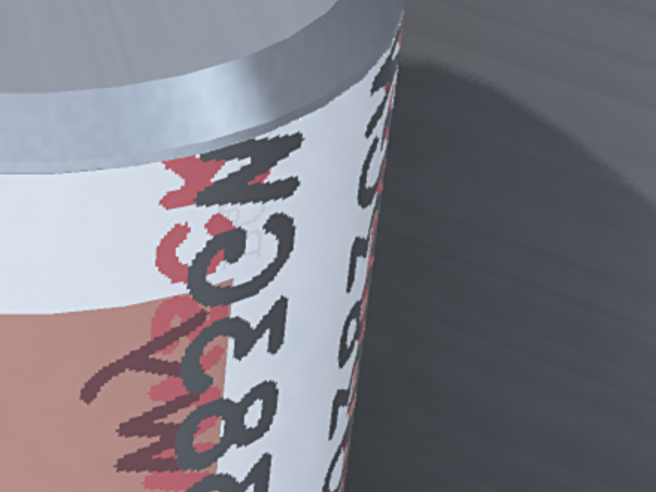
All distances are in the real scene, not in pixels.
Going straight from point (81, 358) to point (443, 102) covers 3.2 inches.
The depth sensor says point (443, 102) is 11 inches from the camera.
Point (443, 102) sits 11 inches from the camera.
